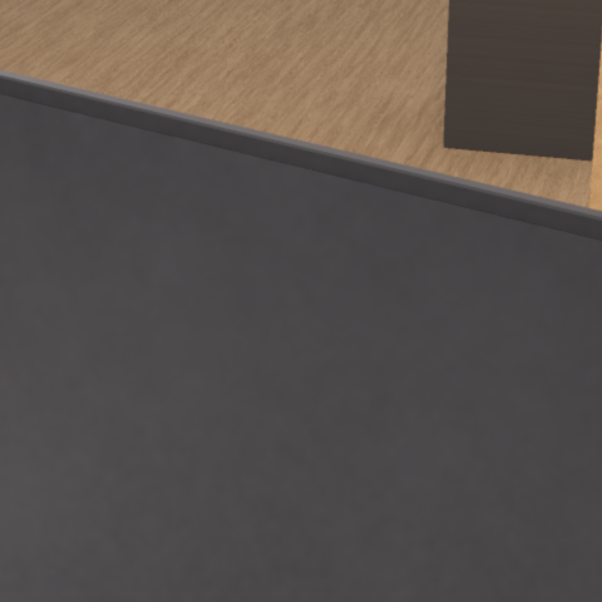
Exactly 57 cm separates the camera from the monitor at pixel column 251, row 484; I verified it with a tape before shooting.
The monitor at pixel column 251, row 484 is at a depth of 57 cm.
